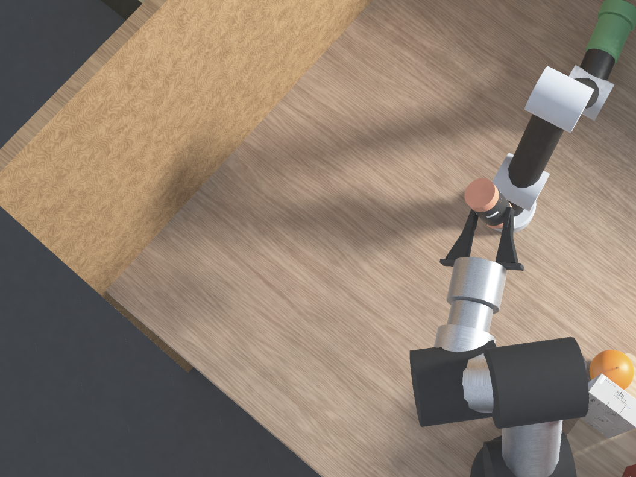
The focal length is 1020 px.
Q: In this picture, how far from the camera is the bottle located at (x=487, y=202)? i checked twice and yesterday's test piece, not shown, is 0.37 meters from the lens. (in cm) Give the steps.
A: Physical span ≈ 7.2 cm
Endpoints: (470, 182), (503, 219)
Apparent span = √((503 − 470)² + (219 − 182)²) = 50 px
Distance = focal length × physical span ÷ apparent span = 1020 × 7.2 ÷ 50 = 146.9 cm
